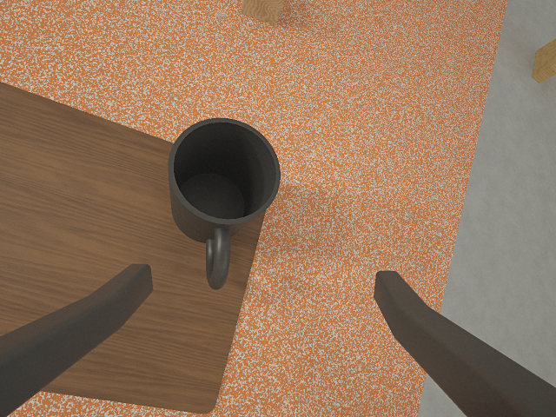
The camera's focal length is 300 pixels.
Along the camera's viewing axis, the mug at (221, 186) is 27 centimeters out.
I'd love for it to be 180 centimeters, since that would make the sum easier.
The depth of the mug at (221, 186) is 27 centimeters.
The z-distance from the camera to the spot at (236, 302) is 25 centimeters.
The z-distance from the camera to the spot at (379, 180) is 33 centimeters.
